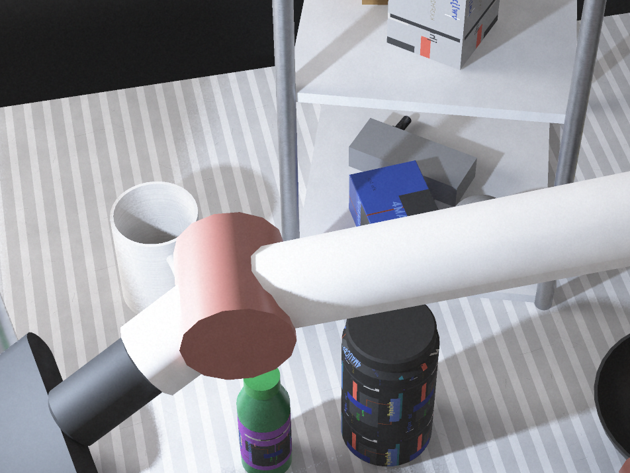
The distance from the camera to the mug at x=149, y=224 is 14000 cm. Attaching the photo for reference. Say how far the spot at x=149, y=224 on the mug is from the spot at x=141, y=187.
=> 5.2 cm.
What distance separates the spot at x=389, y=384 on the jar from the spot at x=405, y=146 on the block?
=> 36.5 cm.
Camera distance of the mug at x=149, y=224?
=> It looks closer to 139.5 cm, so I'd double-check that 14000 cm.
